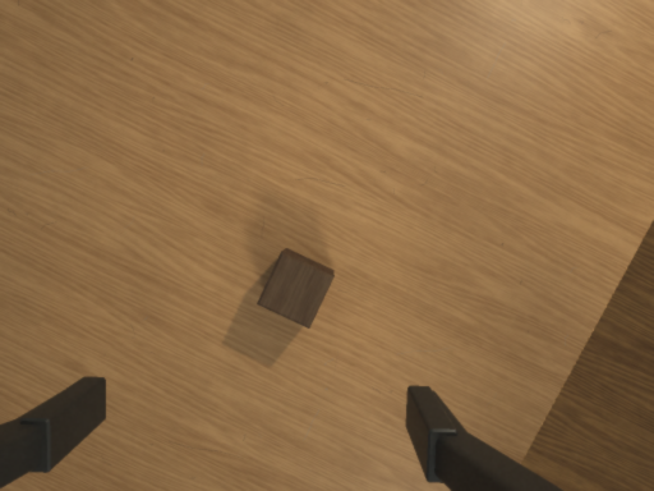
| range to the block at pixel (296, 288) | 22 cm |
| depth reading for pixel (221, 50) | 25 cm |
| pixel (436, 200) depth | 25 cm |
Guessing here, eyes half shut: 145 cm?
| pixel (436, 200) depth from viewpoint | 25 cm |
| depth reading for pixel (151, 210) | 25 cm |
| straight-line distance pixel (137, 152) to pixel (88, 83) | 5 cm |
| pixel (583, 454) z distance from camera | 113 cm |
